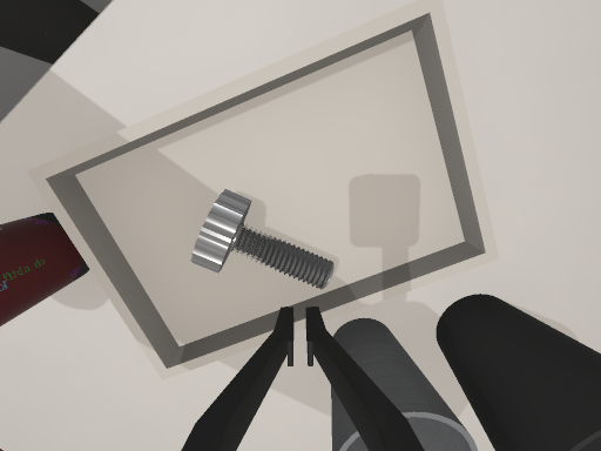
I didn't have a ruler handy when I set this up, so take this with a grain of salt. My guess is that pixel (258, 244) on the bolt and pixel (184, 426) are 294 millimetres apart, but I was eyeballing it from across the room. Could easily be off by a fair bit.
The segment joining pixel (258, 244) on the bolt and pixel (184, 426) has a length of 195 millimetres.
